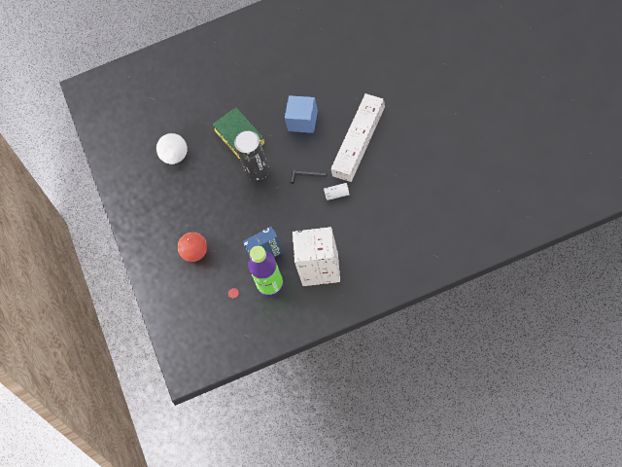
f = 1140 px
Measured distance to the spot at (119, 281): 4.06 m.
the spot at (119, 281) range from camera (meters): 4.06
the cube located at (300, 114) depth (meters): 3.23
